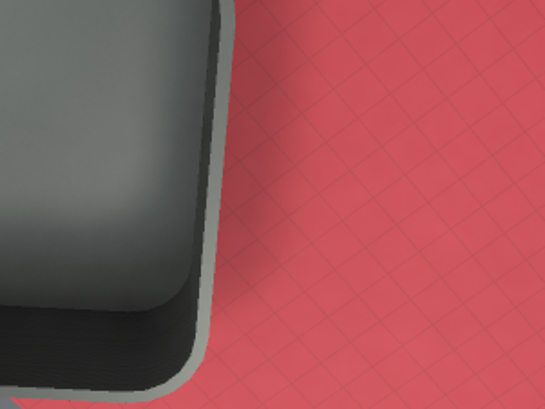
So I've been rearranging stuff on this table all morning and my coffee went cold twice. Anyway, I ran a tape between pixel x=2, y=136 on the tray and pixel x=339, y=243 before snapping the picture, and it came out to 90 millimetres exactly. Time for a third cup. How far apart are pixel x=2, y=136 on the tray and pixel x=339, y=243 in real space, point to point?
90 millimetres
